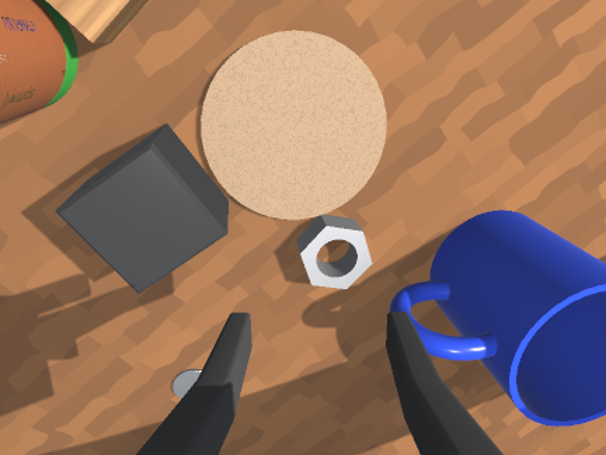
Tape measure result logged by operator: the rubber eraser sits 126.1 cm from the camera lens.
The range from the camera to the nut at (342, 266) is 23.5 cm.
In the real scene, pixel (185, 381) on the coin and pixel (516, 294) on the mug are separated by 17.8 cm, point to point.
